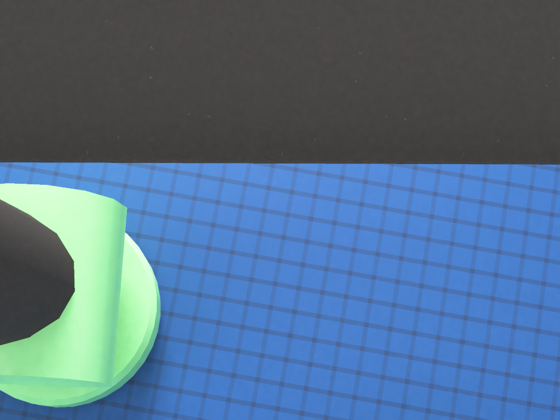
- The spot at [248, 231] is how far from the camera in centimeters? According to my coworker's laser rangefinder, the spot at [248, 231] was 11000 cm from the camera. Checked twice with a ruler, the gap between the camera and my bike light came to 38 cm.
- It looks closer to 79.9 cm, so I'd double-check that 11000 cm.
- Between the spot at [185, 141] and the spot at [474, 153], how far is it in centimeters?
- Approx. 8.3 cm.
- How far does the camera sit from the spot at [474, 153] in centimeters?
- Approx. 29.7 cm.
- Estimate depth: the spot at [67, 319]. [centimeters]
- Approx. 63.8 cm.
